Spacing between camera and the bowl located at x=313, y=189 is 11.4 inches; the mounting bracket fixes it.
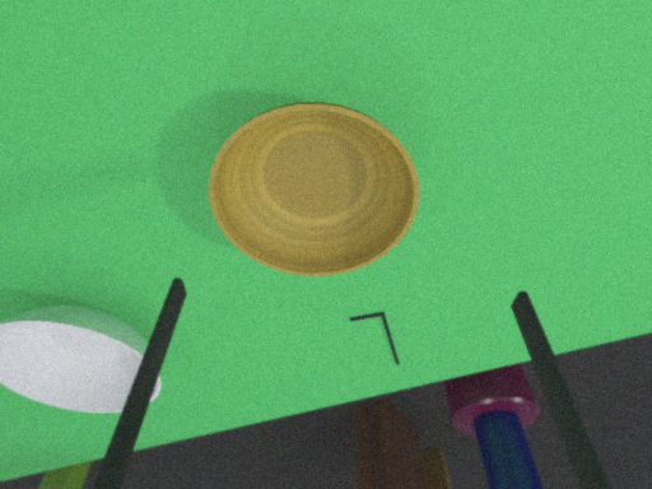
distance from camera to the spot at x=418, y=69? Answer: 9.4 inches
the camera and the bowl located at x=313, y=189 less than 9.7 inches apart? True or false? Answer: false
